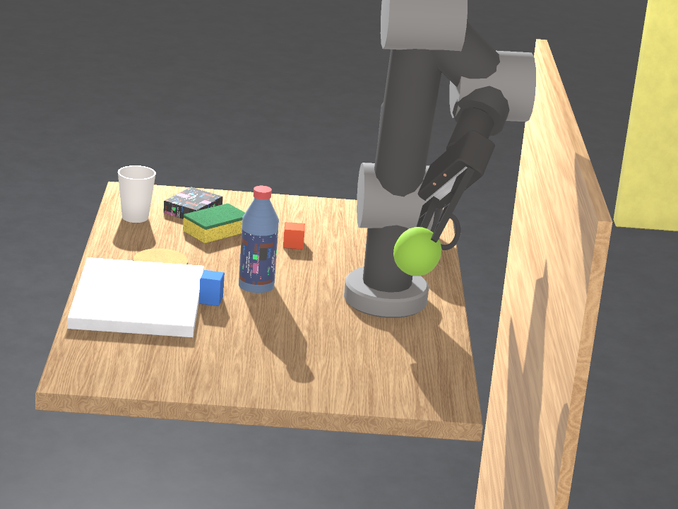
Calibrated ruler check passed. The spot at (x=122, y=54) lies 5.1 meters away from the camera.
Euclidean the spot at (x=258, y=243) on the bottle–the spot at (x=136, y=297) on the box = 0.18 meters
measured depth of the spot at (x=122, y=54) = 5.1 meters
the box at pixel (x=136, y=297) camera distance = 2.28 meters
